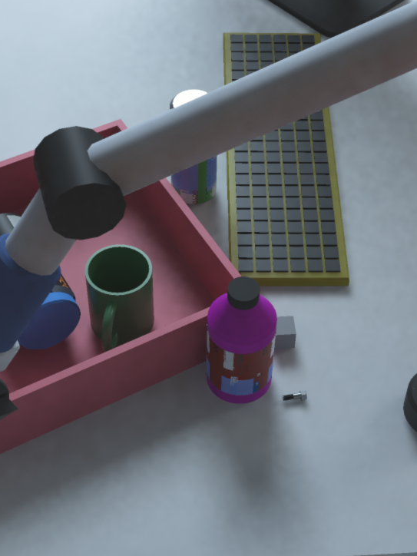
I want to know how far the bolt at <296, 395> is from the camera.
~1.123 meters
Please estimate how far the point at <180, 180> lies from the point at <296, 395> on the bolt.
~0.3 meters
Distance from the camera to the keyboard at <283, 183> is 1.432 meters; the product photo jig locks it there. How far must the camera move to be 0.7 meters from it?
0.732 meters
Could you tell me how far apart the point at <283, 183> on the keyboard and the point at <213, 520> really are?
~0.479 meters
